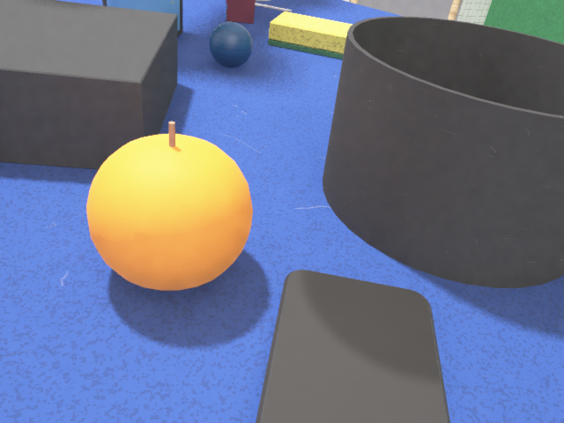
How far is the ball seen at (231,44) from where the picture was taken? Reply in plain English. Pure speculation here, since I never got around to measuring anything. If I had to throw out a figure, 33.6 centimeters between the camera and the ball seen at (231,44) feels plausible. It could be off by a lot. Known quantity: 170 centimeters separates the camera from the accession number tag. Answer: 44.6 centimeters or so.
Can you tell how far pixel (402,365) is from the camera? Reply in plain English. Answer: Somewhere near 18.6 centimeters.
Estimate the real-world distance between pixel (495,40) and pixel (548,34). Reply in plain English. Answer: Approximately 400.9 centimeters.
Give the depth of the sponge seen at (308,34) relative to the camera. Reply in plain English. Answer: Close to 53.9 centimeters.
